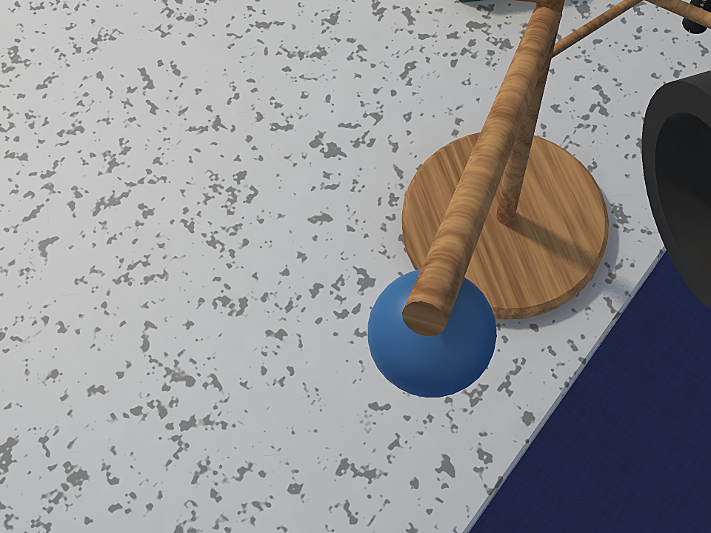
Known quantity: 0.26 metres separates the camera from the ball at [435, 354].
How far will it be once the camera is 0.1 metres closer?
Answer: 0.16 metres
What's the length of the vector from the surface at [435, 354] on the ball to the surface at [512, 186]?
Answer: about 0.281 metres
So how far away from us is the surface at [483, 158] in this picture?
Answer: about 0.294 metres
